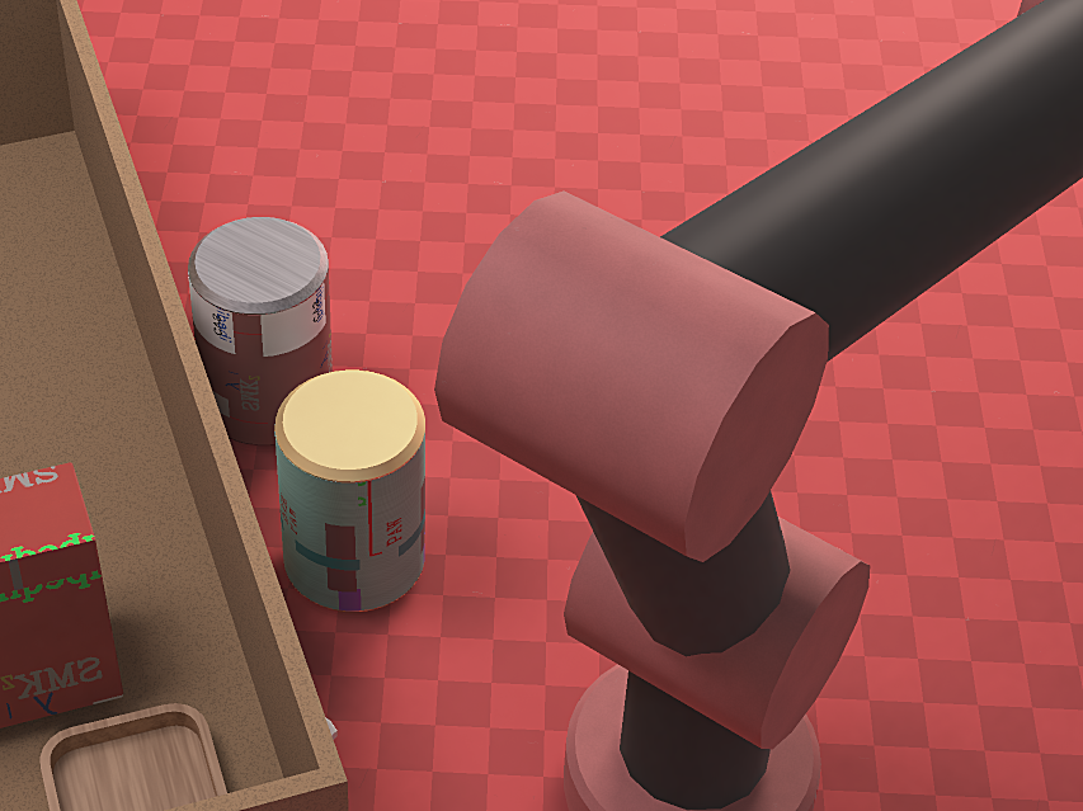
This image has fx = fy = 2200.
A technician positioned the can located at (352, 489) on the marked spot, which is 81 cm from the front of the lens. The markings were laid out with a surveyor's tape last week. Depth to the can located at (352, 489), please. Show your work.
Depth ~ 81.0 cm (from the question)
So the depth is 81.0 cm.
